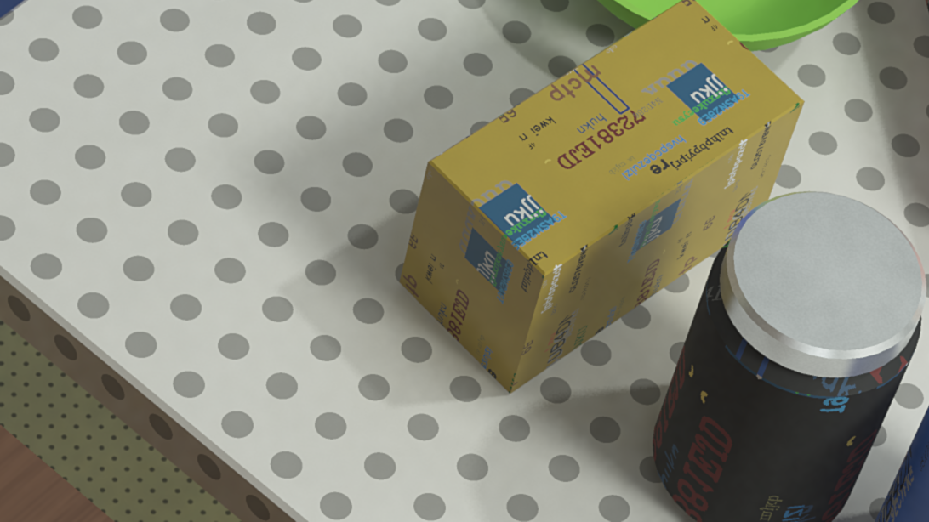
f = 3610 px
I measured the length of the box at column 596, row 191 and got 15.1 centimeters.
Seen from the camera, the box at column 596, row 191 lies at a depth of 125.5 centimeters.
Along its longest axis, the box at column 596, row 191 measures 15.1 centimeters.
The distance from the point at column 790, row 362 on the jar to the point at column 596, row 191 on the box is 11.2 centimeters.
